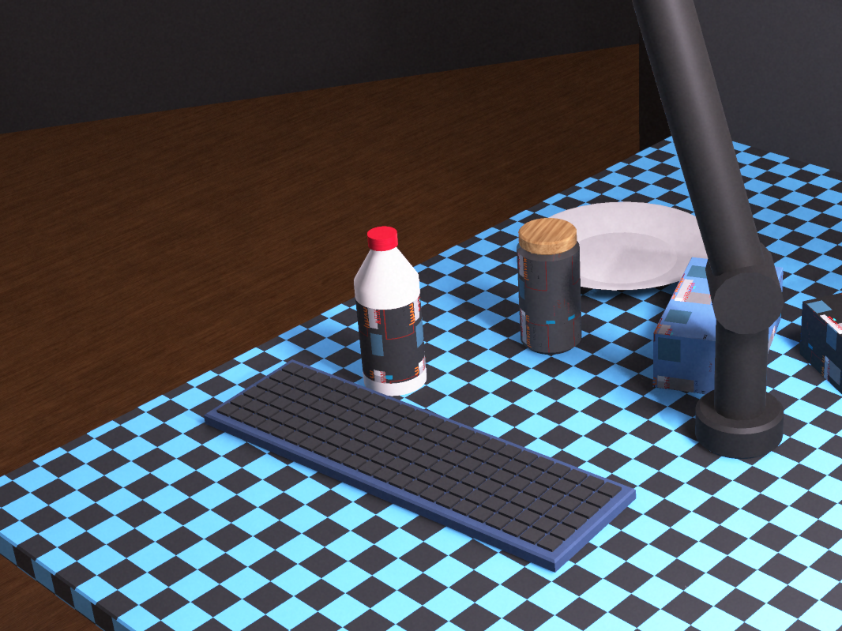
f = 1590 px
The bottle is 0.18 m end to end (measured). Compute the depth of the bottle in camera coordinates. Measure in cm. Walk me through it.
Real span = 18.0 cm, as given
Endpoints: (381, 226), (396, 395)
Apparent span = √((396 - 381)² + (395 - 226)²) = 170 px
Depth = focal length · real span / apparent span = 1590 · 18.0 / 170 = 168.4 cm
